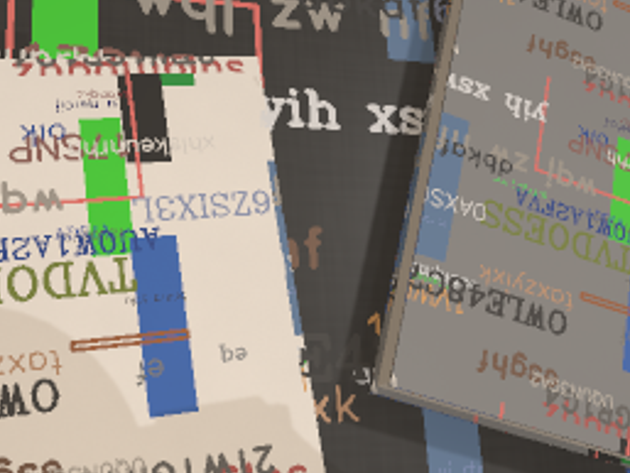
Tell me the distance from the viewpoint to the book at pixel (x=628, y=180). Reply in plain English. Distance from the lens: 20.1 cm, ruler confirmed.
20.1 cm, going by the figure you gave.
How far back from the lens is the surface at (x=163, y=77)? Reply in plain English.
18.6 cm from the camera.
